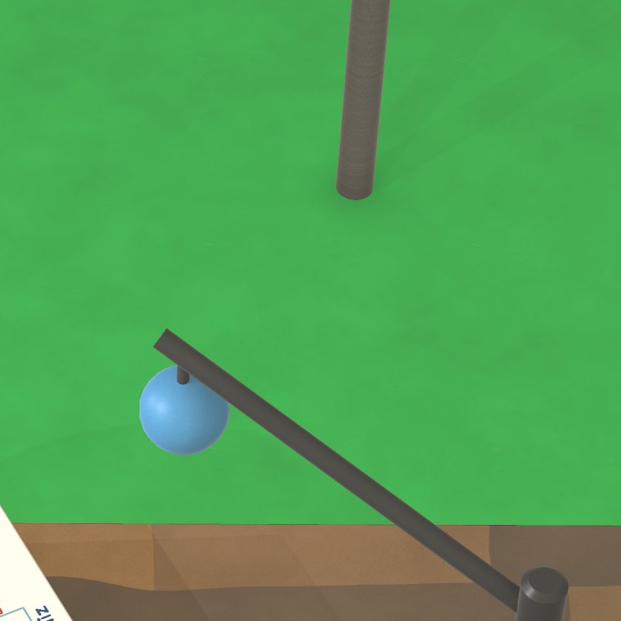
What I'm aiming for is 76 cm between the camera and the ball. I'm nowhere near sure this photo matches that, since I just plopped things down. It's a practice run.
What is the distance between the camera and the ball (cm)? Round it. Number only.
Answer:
102
